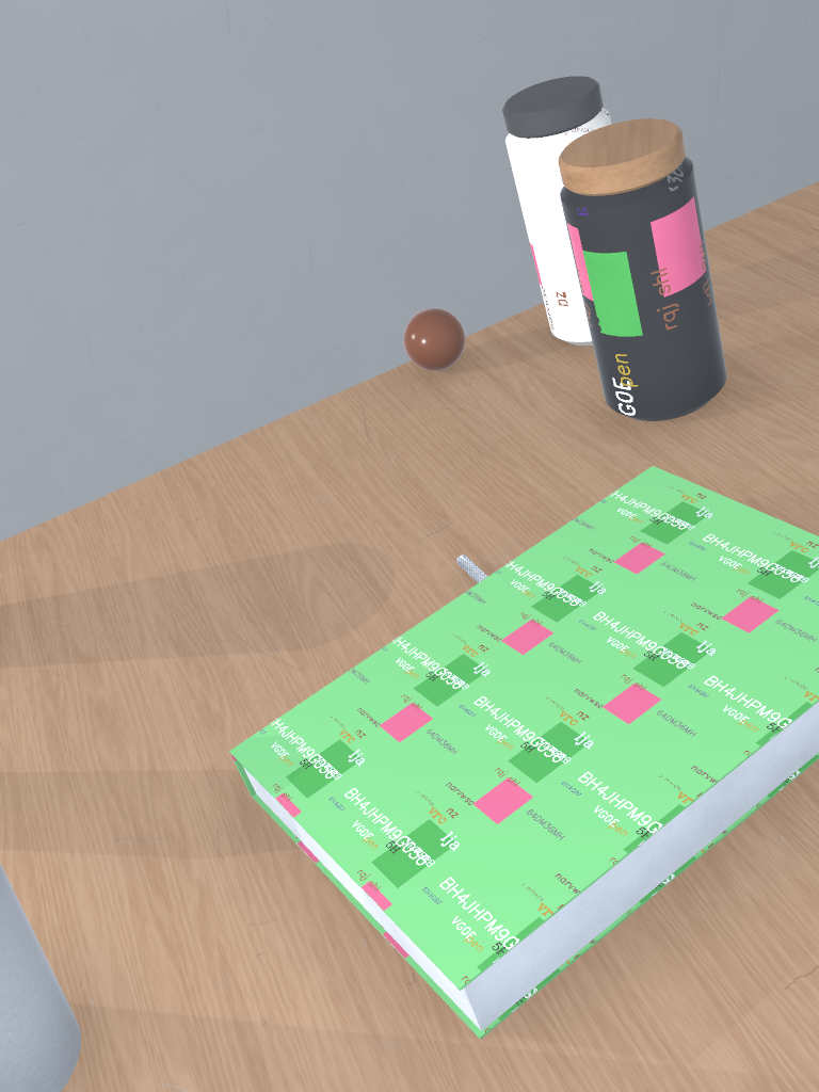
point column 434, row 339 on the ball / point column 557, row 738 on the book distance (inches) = 14.8
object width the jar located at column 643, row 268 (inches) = 2.6
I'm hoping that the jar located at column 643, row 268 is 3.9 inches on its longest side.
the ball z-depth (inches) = 32.2
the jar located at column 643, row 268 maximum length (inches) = 6.2
